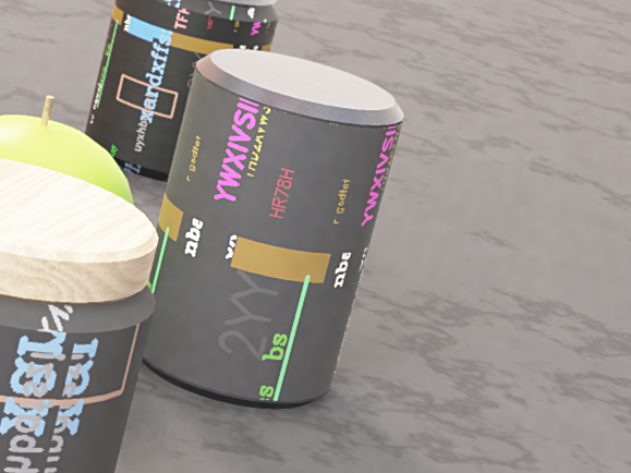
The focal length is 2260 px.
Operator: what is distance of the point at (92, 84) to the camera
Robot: 117.3 cm.
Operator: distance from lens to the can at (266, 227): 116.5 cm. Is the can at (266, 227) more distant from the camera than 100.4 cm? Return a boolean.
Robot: True
